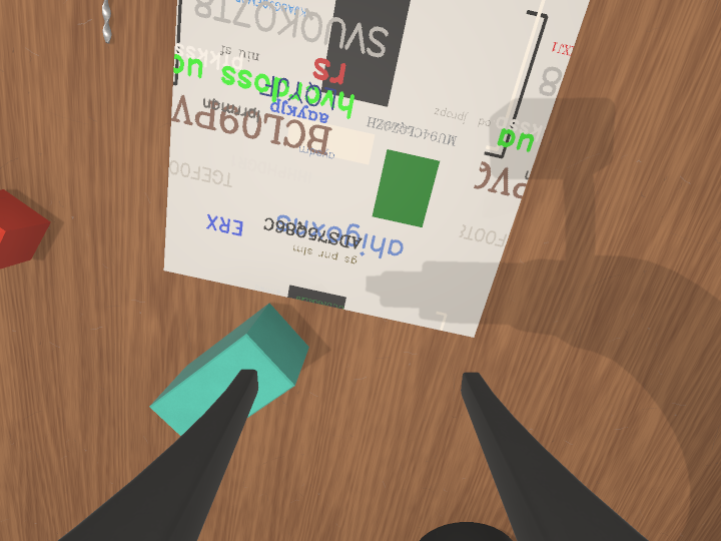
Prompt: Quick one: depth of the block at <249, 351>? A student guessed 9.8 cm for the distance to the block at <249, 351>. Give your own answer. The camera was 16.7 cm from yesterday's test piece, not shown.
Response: Around 20.4 cm

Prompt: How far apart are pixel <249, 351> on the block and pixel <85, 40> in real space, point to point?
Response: Around 19.5 cm

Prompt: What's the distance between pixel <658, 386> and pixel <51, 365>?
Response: Around 42.9 cm

